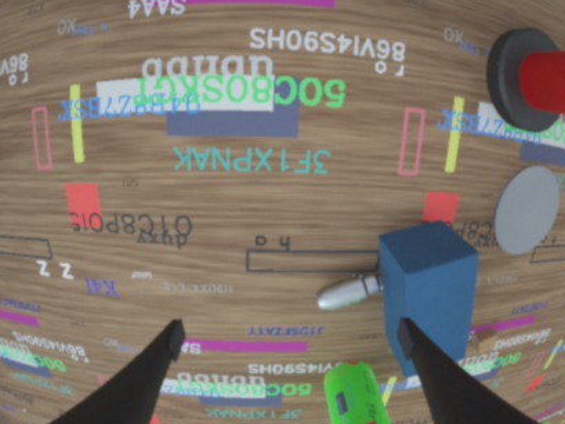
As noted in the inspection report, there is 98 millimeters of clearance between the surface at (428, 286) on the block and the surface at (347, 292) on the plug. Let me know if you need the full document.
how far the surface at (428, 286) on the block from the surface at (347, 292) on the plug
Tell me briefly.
It comes to 98 millimeters.
